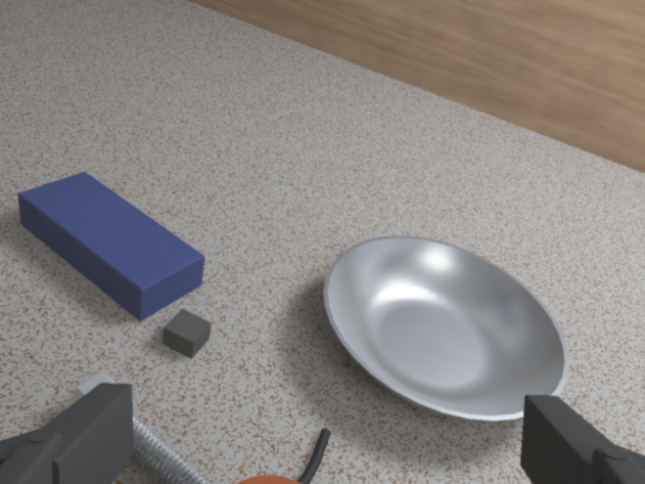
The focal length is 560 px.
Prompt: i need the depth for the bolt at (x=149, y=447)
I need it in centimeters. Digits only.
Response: 28

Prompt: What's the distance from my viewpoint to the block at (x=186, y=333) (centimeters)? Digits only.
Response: 34

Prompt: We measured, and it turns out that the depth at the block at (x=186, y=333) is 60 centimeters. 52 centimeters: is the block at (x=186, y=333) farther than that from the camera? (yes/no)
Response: Yes

